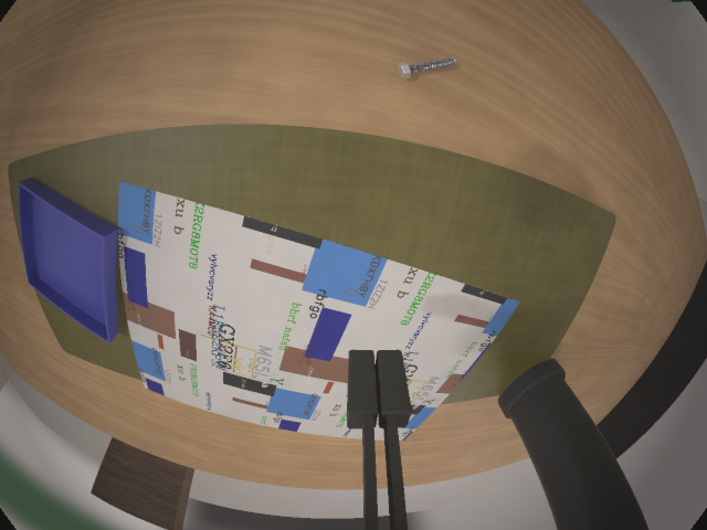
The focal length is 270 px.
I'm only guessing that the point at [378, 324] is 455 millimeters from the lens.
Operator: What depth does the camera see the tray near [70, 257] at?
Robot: Estimated at 125 millimeters.
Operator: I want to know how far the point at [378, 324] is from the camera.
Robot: About 177 millimeters from the camera.
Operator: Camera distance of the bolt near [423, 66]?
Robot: Depth: 105 millimeters.
